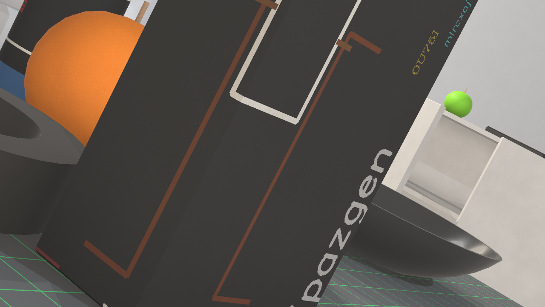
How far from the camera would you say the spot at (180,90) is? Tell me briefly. The camera is 26.3 cm from the spot at (180,90).
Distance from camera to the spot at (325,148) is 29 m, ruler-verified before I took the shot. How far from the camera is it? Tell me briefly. That 29 m doesn't fit this picture. I'd estimate 29 cm.
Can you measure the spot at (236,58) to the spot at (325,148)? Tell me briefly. Looks like 5 cm.
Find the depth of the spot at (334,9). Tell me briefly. About 26.3 cm.
